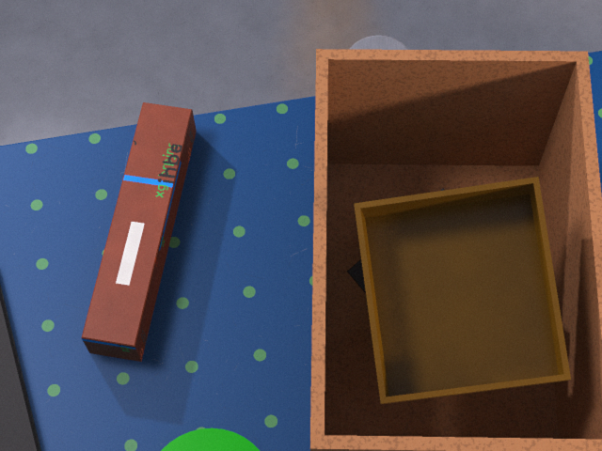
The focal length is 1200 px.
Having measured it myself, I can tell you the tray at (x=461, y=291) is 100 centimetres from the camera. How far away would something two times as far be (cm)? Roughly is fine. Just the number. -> 200
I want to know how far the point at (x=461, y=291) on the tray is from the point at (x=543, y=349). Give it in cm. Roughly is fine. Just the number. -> 8
